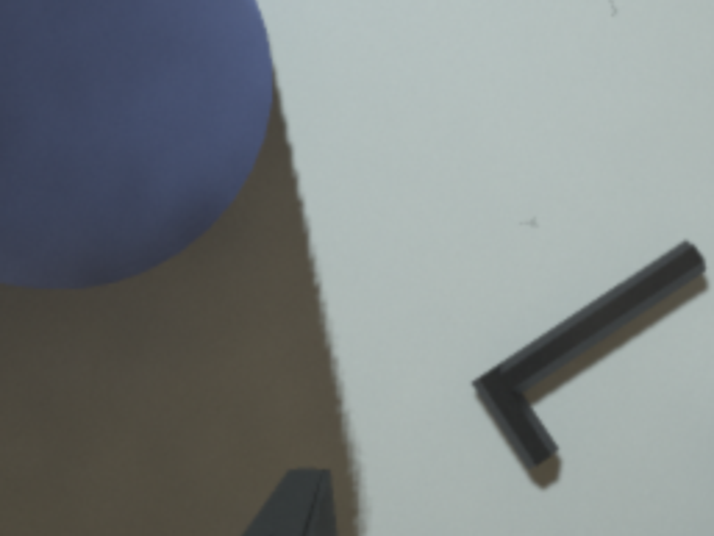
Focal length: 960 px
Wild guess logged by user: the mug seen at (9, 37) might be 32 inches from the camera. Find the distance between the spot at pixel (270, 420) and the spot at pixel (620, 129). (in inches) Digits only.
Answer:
3.2
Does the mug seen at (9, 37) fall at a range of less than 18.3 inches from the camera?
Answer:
Yes
